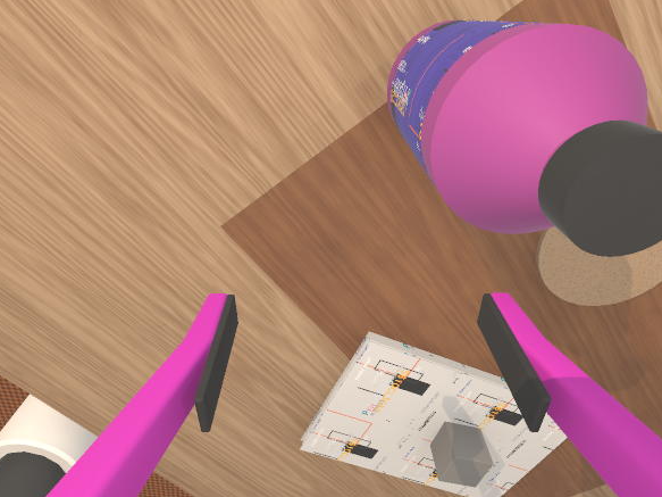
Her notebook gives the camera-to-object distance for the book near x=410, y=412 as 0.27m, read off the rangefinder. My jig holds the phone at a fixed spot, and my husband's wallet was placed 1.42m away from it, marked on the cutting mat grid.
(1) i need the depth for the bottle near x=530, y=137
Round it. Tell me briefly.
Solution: Measured from the camera, the bottle near x=530, y=137 is 0.08m away.
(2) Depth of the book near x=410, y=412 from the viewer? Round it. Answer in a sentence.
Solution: The z-distance from the camera to the book near x=410, y=412 is 0.27m.
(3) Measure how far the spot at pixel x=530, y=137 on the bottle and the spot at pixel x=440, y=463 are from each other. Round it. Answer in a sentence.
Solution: The direct distance between the spot at pixel x=530, y=137 on the bottle and the spot at pixel x=440, y=463 works out to 0.24m.
